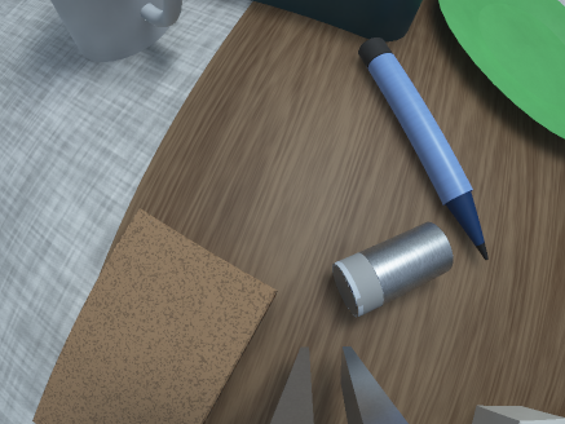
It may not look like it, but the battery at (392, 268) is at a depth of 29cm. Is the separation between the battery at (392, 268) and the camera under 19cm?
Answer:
No.
